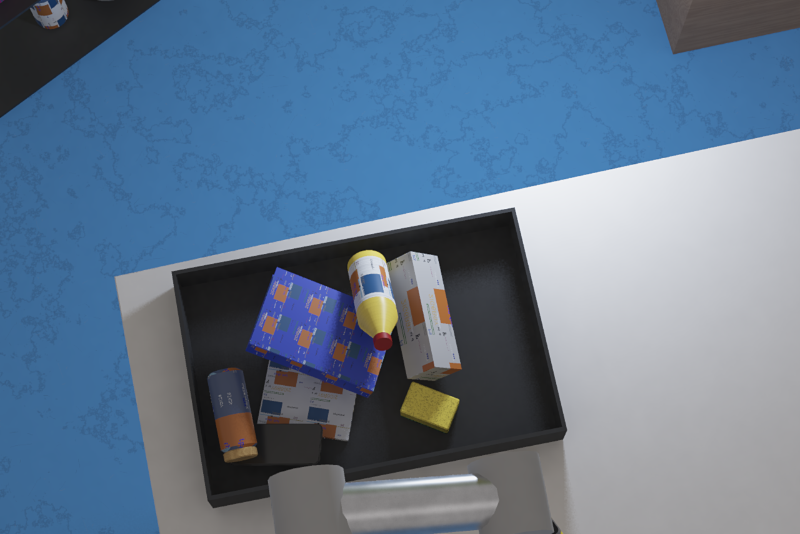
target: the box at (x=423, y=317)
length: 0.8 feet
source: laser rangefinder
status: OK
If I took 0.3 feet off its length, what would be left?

That comes to 0.5 feet.

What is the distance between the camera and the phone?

That's 9.4 feet.

